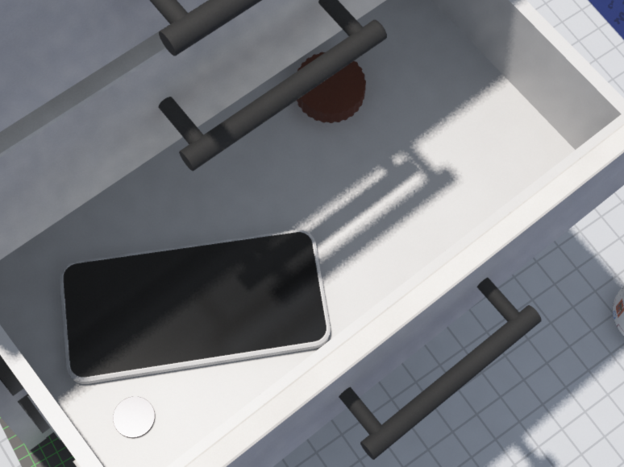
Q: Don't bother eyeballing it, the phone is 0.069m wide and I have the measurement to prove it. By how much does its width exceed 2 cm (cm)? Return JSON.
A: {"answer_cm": 4.9}
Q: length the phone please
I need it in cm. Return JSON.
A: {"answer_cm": 14.2}
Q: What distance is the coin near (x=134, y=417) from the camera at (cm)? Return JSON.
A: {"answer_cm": 65.5}
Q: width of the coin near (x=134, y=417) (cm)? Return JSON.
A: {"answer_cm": 2.2}
